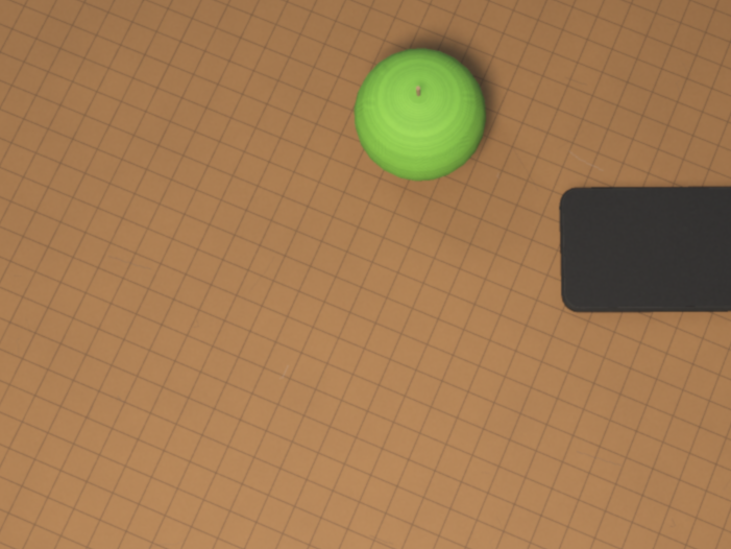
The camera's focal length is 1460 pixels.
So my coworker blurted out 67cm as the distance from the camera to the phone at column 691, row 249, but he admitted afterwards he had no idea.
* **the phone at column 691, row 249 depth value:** 86cm
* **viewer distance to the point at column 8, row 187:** 91cm
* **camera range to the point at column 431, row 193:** 89cm
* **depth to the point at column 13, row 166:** 91cm
